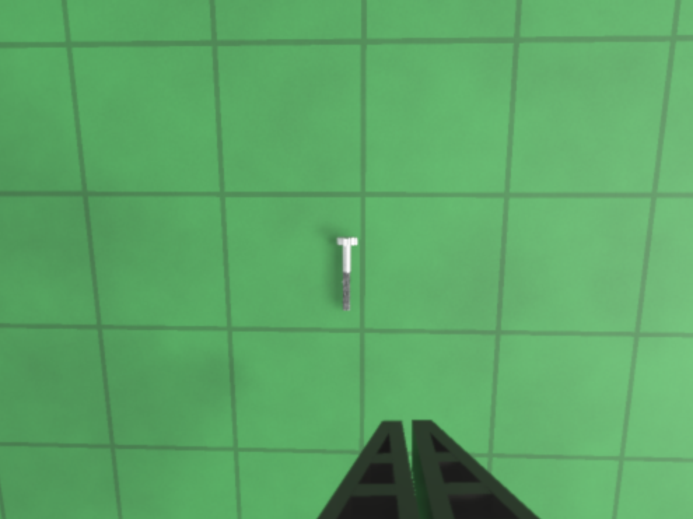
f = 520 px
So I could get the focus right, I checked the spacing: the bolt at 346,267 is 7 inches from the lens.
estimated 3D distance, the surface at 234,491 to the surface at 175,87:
6 inches.
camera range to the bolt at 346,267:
7 inches.
